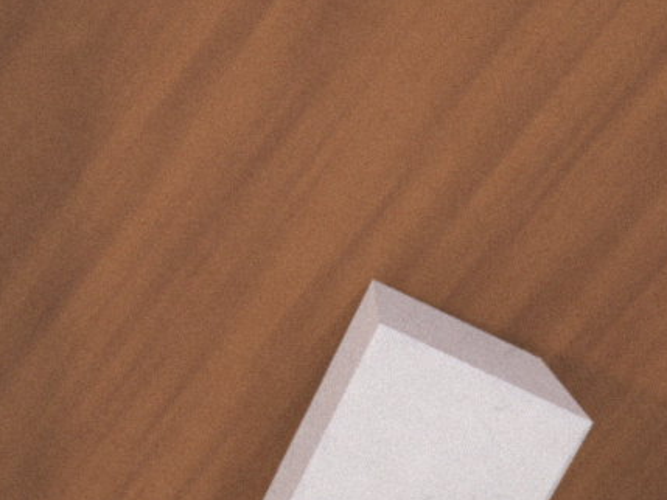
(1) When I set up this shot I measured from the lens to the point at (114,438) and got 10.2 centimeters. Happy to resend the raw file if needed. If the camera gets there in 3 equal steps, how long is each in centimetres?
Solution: 3.4 centimeters
